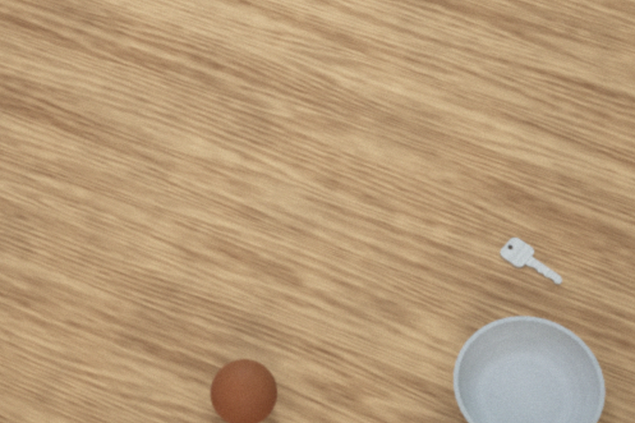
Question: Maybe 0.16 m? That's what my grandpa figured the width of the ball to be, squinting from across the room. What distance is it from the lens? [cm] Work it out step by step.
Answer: Actual size ≈ 4.1 cm
Opposite edges: (220, 369), (267, 415)
Size in pixels = sqrt((267 - 220)^2 + (415 - 369)^2) = 66 px
Focal length ≈ 1150 px
Distance from the camera = focal length * actual size / size in pixels = 1150 * 4.1 / 66 = 71.4 cm
